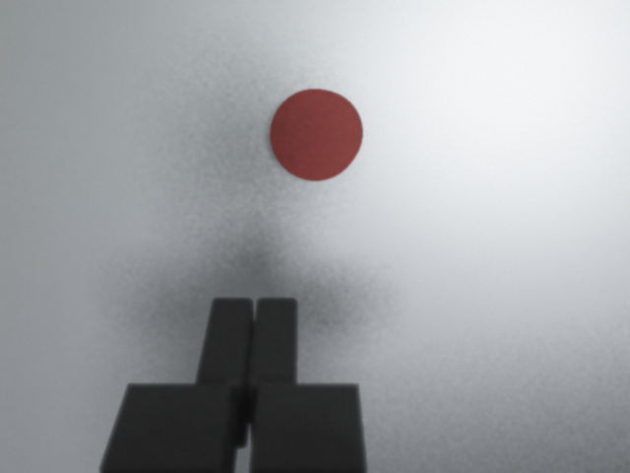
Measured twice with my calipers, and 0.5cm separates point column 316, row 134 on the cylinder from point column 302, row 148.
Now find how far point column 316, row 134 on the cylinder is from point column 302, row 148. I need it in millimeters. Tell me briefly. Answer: 5 mm, as you mentioned.
